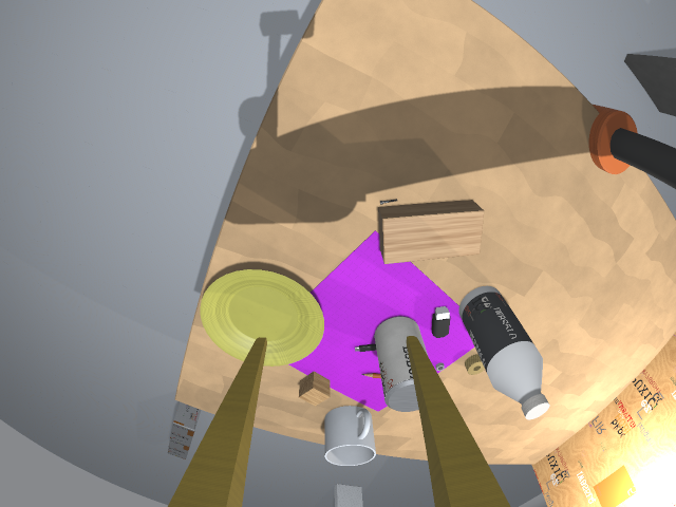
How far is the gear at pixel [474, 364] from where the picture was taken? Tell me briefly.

Depth: 496 mm.

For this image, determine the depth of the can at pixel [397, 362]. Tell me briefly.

Maybe 382 mm.

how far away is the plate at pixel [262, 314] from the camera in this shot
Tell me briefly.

Around 445 mm.

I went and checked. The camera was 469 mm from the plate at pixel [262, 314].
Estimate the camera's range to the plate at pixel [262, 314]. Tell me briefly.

The camera is 469 mm from the plate at pixel [262, 314].

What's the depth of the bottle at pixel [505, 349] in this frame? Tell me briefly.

The camera is 356 mm from the bottle at pixel [505, 349].

